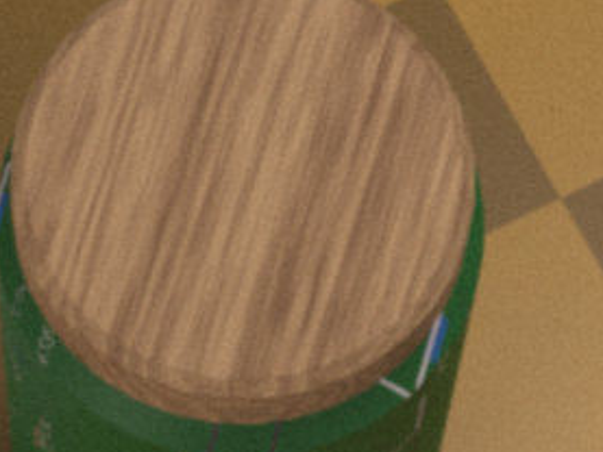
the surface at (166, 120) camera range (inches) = 23.3
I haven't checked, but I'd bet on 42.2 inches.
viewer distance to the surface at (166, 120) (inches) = 23.3
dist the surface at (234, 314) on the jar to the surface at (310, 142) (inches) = 1
